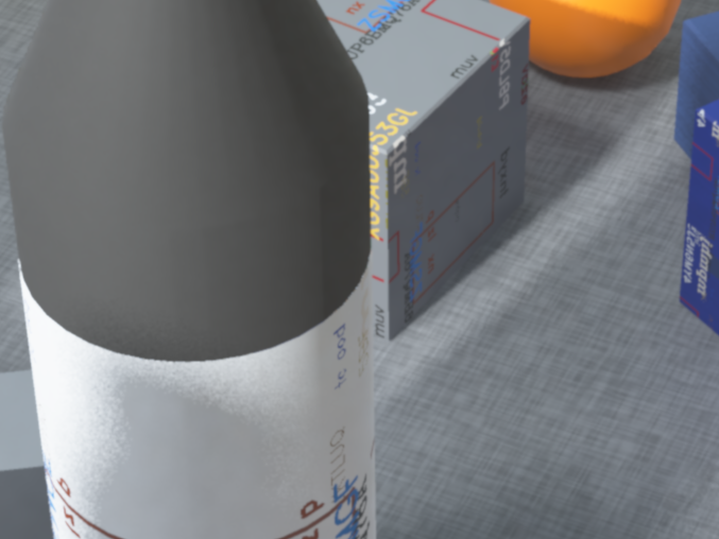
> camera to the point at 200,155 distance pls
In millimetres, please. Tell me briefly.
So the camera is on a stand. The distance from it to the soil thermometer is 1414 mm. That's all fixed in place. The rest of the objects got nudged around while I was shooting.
About 530 mm from the camera.
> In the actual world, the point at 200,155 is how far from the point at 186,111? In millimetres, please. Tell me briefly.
About 9 mm apart.
